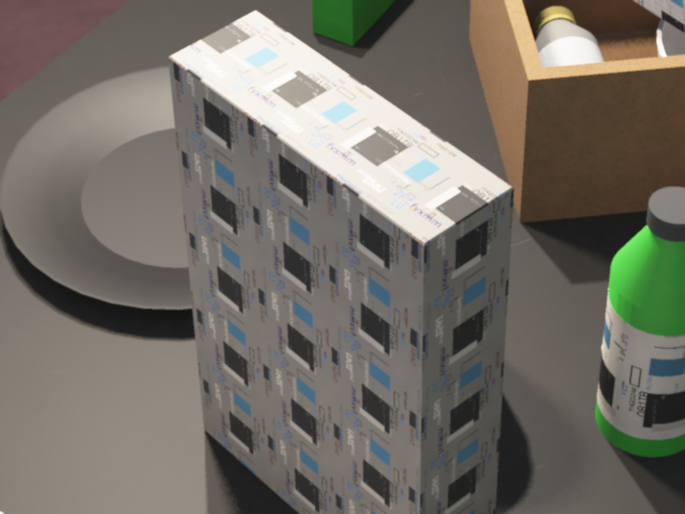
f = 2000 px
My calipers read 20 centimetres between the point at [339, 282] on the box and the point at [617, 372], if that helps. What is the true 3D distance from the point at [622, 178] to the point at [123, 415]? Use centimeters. 30.7
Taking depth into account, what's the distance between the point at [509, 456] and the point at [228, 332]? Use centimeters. 16.3
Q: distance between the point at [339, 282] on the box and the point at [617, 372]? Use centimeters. 20
